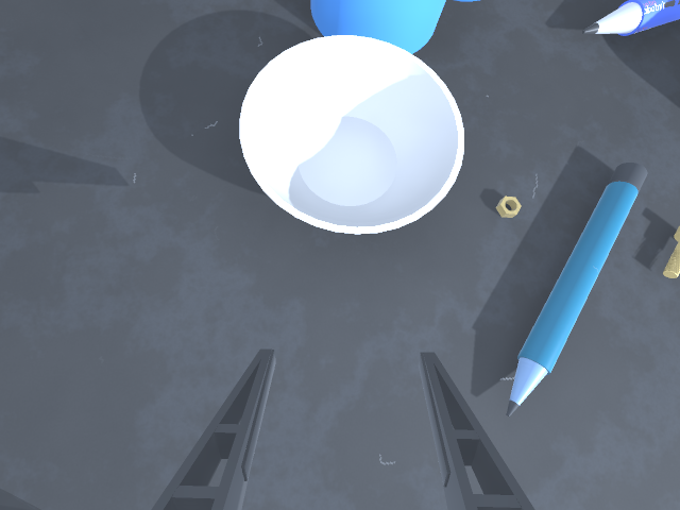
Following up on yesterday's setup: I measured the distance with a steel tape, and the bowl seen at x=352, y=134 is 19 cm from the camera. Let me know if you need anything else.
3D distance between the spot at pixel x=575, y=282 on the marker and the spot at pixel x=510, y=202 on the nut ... 4.9 cm
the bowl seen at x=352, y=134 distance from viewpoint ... 19 cm
